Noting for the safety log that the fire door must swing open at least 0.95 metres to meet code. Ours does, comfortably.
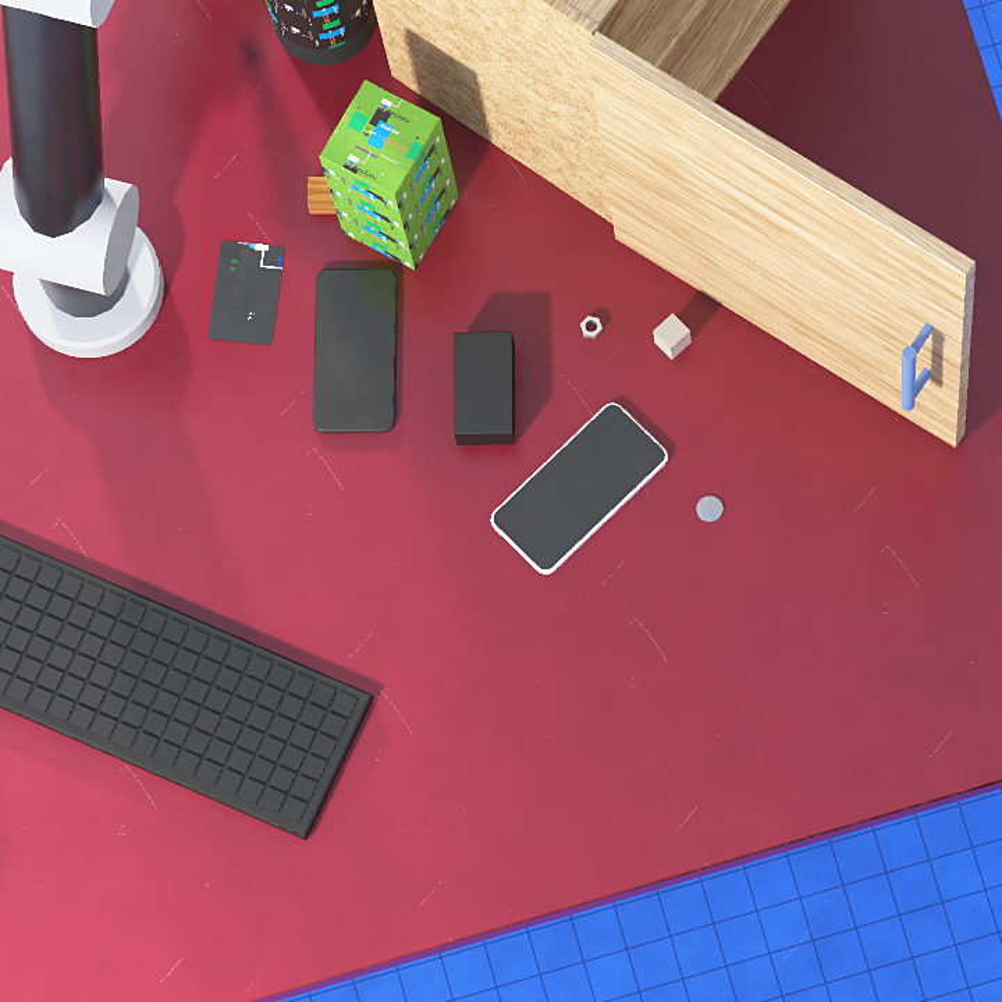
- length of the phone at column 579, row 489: 0.14 metres
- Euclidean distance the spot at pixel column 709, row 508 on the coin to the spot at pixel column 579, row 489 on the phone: 0.11 metres
